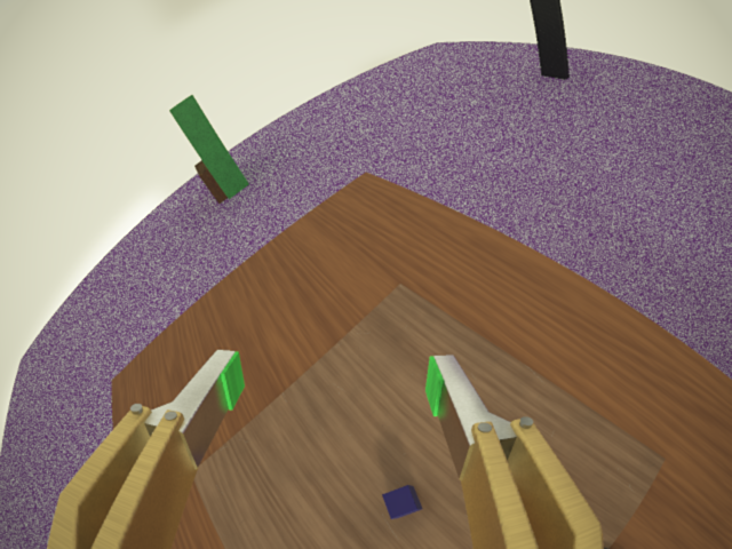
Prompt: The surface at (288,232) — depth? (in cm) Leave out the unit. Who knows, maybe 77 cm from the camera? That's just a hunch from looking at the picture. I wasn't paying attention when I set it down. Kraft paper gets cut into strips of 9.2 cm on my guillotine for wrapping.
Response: 66.5

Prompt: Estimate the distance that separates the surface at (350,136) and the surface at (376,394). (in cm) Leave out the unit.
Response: 247.1

